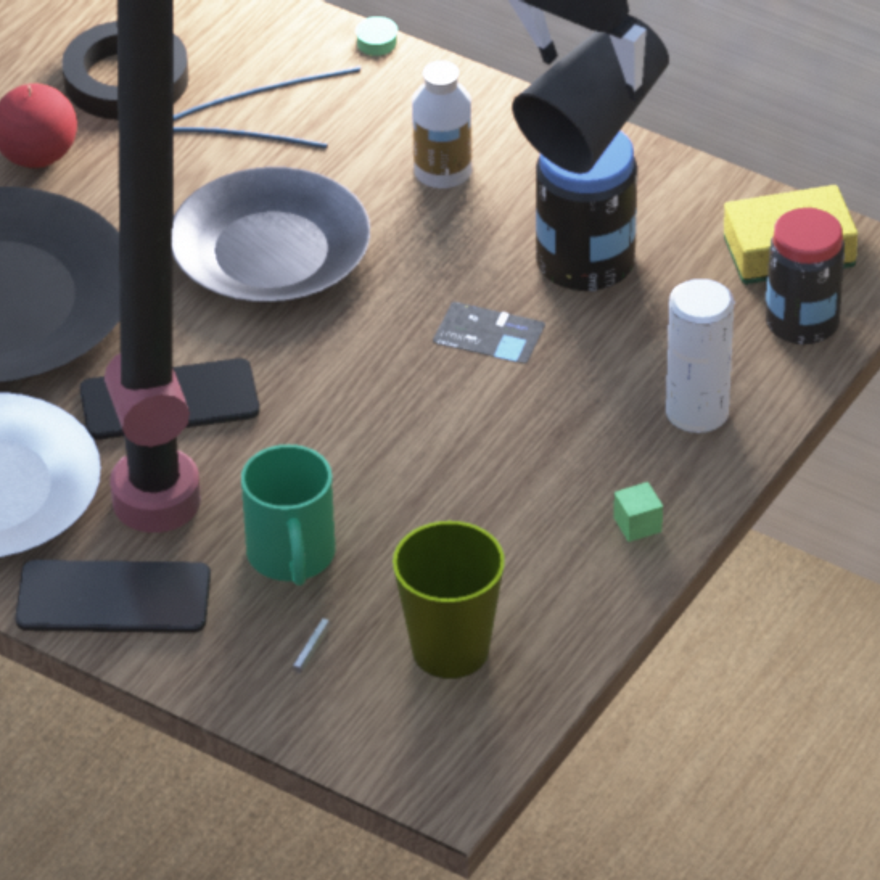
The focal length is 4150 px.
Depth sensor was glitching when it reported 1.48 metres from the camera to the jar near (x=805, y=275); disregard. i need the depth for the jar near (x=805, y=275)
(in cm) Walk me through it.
Real size ≈ 11.8 cm
Edges: (801, 343), (809, 208)
Apparent size = √((809 − 801)² + (343 − 208)²) = 135 px
Distance from the camera = focal length × real size ÷ apparent size = 4150 × 11.8 ÷ 135 = 362.7 cm
